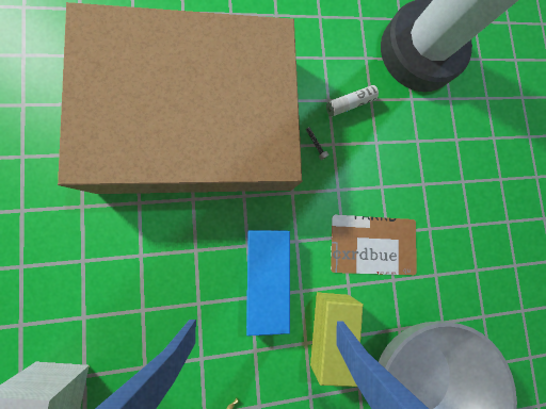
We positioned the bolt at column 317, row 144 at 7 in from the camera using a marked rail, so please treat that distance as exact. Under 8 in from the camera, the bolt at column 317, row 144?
Yes.

